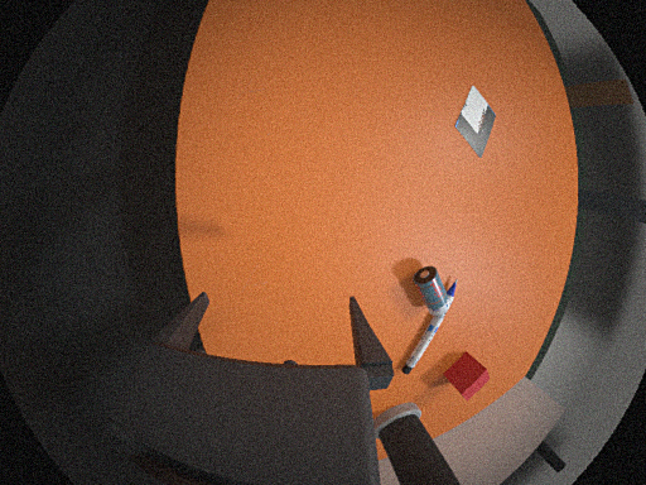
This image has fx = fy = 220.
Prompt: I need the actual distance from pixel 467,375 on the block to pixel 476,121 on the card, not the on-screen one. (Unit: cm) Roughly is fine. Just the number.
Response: 35

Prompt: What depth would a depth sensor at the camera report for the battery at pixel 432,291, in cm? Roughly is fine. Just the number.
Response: 18

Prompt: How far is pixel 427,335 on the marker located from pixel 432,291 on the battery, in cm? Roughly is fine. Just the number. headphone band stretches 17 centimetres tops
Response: 7

